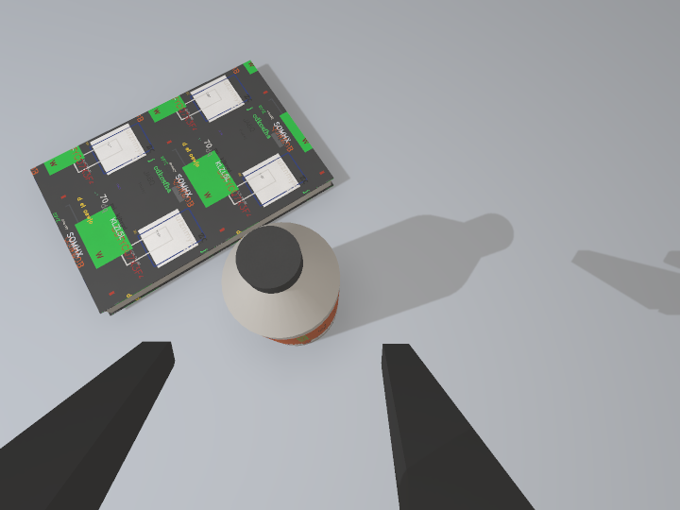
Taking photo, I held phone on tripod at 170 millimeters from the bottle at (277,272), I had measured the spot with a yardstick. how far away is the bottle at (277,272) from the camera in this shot 170 millimeters
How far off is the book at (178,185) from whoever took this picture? 324 millimeters
